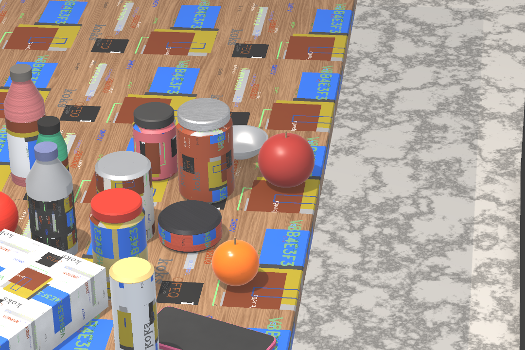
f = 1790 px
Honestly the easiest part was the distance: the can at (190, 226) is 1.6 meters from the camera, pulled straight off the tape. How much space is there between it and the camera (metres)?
1.6 meters.
